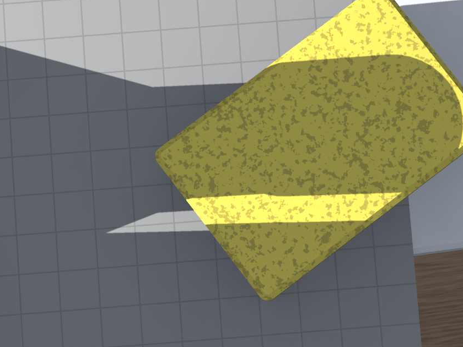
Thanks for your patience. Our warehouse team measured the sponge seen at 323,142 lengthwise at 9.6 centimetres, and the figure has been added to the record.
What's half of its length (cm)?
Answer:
4.8
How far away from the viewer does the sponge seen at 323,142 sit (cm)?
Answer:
38.5
